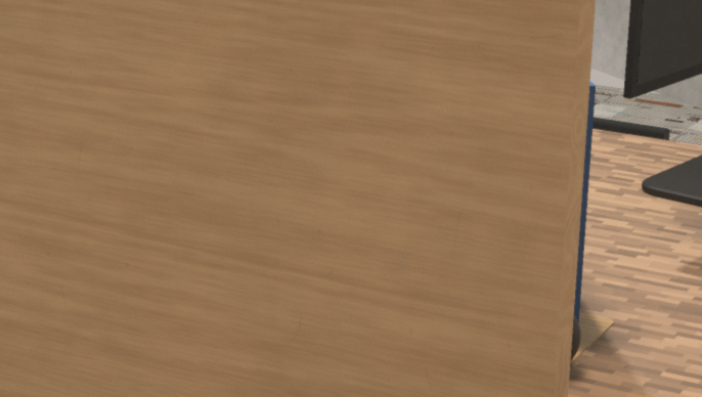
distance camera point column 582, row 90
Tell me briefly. Approximately 82 centimetres.
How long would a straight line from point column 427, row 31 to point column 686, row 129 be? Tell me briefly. Around 496.1 centimetres, point to point.
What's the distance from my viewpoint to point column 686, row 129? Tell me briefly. 569.2 centimetres or so.
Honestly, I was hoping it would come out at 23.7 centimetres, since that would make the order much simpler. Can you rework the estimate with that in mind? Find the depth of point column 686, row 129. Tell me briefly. Approximately 569.2 centimetres.
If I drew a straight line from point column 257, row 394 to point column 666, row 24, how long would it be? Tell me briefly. 89.1 centimetres
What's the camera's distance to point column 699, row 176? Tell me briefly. Approximately 194.9 centimetres.
